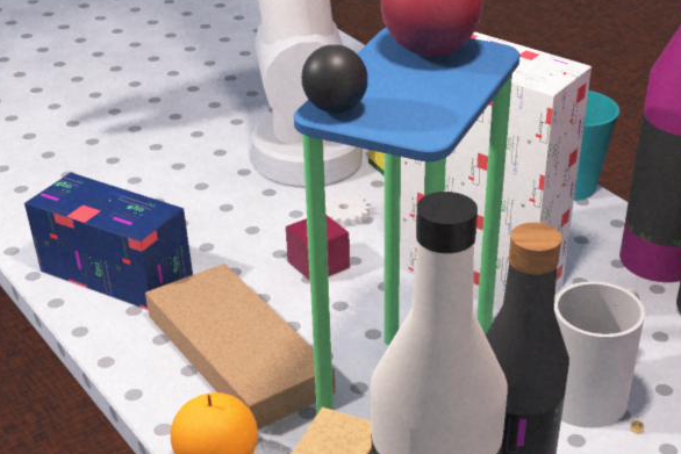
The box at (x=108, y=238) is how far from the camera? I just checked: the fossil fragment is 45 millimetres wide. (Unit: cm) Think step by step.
Actual size ≈ 9.2 cm
Endpoints: (91, 288), (125, 189)
Size in the image = √((125 − 91)² + (288 − 189)²) = 105 px
Focal length ≈ 1090 px
Distance = focal length × actual size ÷ size in the image = 1090 × 9.2 ÷ 105 = 95.5 cm
